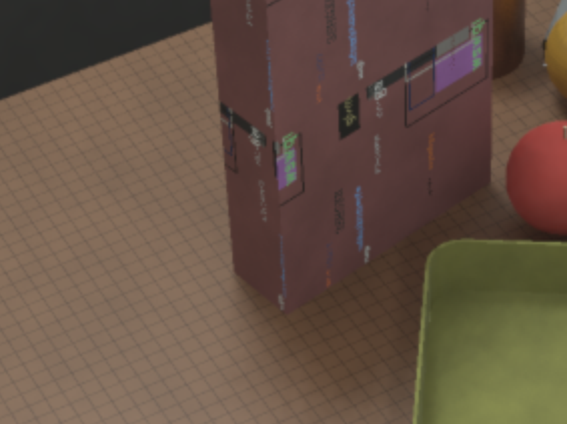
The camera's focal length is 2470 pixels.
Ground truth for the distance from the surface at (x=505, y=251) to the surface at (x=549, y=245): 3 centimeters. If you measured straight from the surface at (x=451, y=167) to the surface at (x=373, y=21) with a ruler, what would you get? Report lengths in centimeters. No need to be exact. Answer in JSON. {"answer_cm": 18}
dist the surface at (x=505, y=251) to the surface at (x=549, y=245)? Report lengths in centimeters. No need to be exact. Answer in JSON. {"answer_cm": 3}
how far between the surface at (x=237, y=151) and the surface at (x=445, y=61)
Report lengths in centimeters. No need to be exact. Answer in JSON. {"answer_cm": 15}
